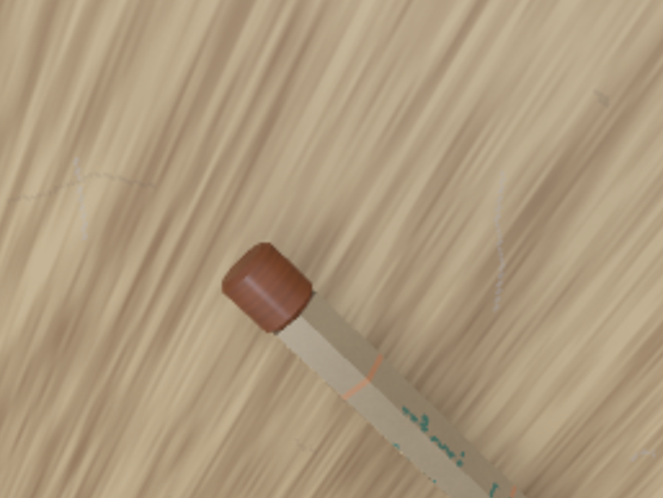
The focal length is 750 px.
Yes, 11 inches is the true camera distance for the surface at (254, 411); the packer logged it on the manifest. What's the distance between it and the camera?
11 inches

